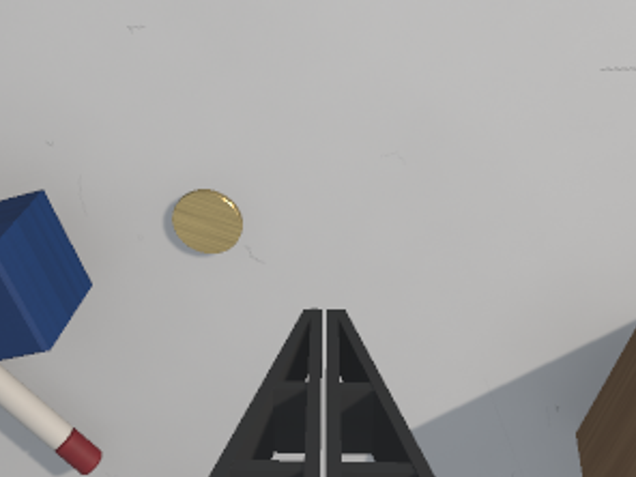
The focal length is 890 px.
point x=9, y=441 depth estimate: 283 millimetres
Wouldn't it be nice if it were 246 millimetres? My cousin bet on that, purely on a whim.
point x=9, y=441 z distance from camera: 283 millimetres
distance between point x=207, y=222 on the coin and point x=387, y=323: 55 millimetres
